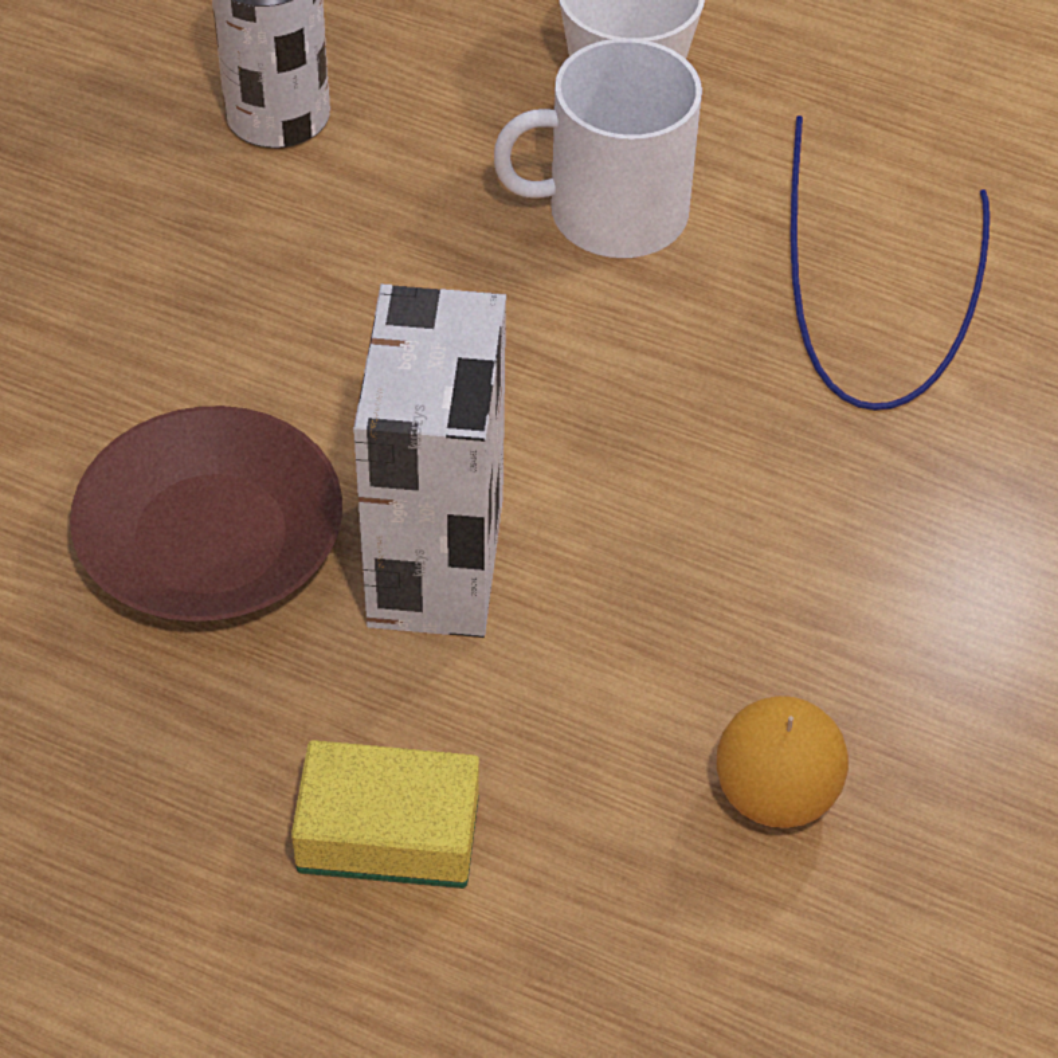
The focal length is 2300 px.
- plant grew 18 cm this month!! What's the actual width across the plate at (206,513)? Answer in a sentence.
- It measures about 14.5 cm.
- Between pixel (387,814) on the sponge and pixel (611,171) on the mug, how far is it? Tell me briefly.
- Just about 42.7 cm.
